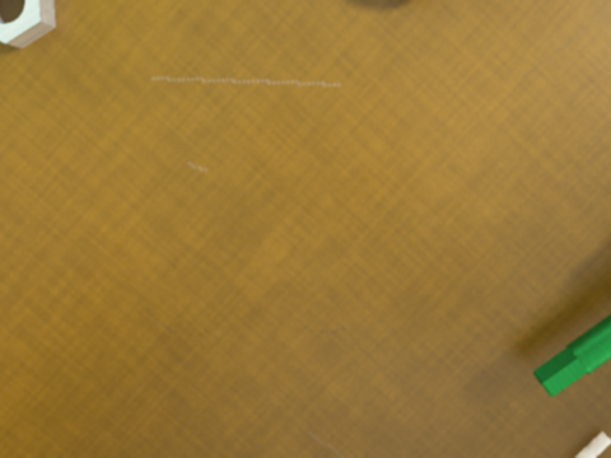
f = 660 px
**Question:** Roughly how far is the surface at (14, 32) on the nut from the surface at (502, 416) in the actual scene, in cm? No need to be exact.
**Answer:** 15

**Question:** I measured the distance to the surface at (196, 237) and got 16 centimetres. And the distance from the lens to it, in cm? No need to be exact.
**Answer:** 16

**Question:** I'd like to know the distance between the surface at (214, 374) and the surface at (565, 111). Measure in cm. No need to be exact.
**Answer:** 11

